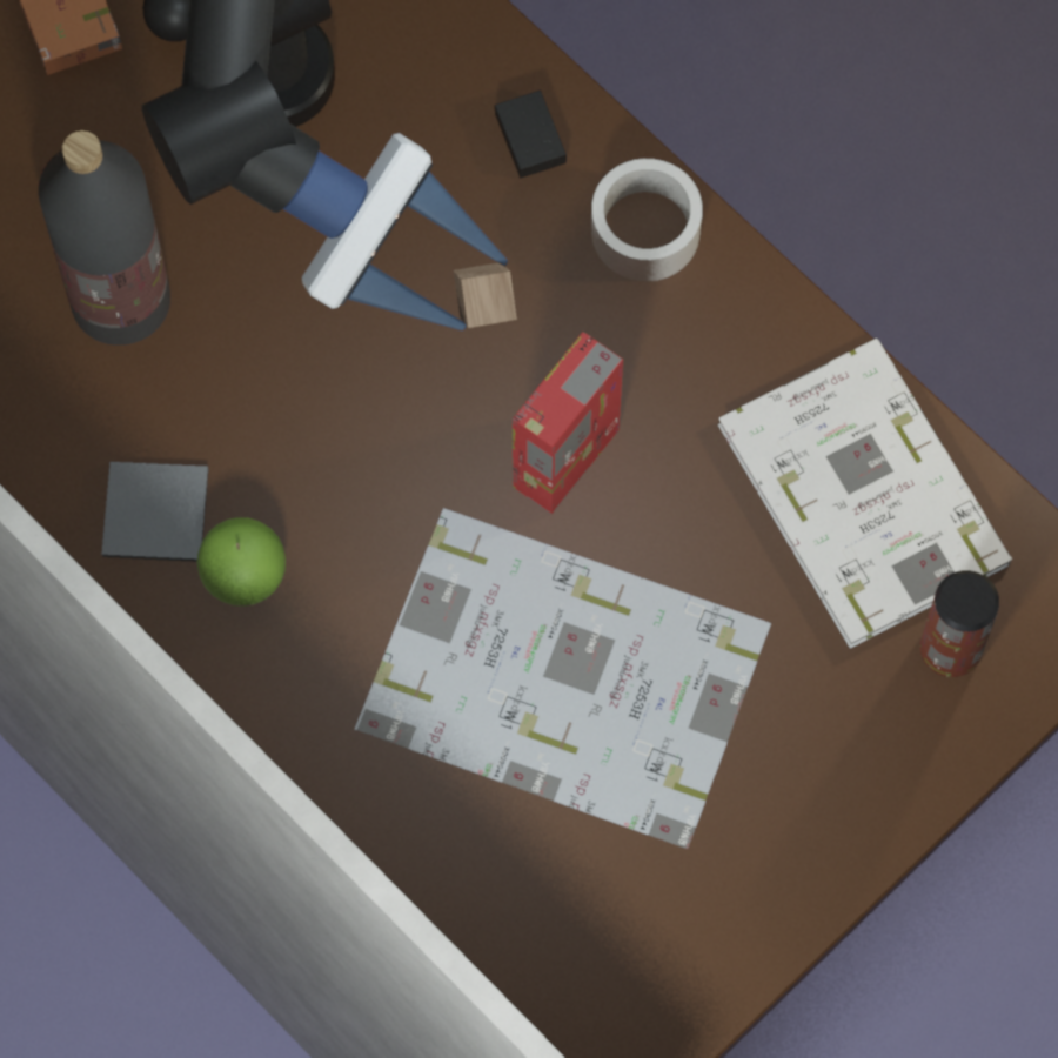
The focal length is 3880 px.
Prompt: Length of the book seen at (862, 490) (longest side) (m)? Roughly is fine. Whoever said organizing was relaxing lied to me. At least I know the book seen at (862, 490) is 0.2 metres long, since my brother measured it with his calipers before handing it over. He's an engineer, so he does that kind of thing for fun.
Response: 0.2 metres.

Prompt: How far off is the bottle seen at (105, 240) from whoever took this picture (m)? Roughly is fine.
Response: The camera is 2.8 metres from the bottle seen at (105, 240).

